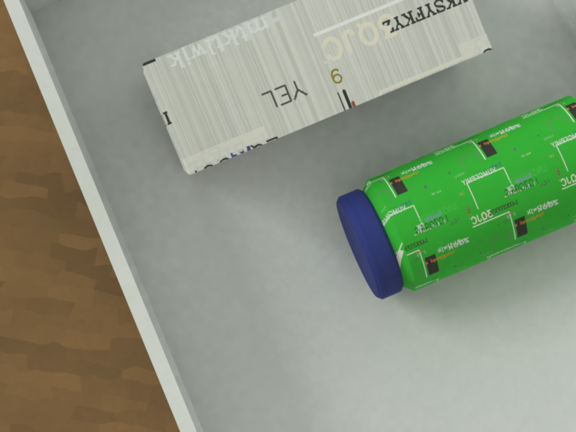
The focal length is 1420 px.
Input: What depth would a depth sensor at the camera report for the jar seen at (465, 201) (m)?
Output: 0.746 m
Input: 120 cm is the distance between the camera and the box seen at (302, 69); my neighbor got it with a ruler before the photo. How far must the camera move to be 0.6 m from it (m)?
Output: 0.6 m
